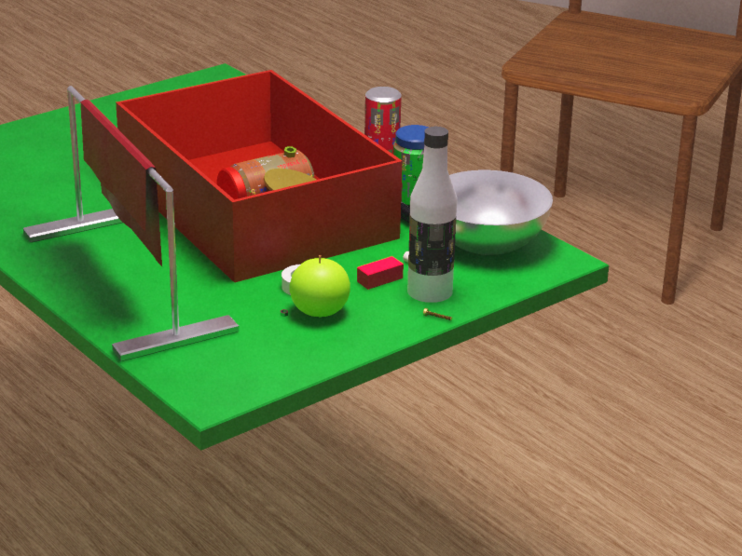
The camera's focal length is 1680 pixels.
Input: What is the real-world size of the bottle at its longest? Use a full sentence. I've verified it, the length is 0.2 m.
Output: The span of the bottle along its longest direction is 0.2 m.
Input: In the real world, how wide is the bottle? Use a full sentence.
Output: Edge to edge, the bottle spans 0.05 m.
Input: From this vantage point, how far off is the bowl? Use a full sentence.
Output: The camera depth at the bowl is 2.01 m.
